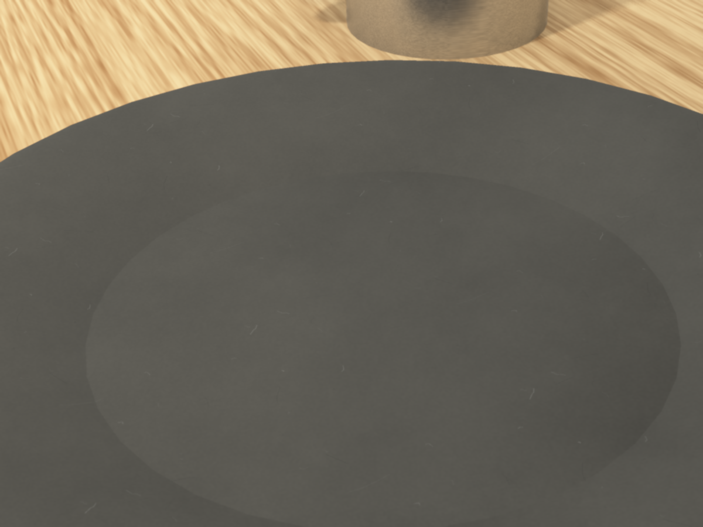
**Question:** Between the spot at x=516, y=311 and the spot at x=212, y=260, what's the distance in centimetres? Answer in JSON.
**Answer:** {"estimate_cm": 8.2}

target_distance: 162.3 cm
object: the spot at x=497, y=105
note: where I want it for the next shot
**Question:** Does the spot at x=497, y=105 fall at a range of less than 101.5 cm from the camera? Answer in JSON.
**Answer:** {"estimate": true}

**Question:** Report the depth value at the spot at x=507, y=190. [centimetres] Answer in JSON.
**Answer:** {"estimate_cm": 33.4}

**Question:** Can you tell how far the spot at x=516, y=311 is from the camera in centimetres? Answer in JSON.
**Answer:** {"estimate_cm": 28.5}

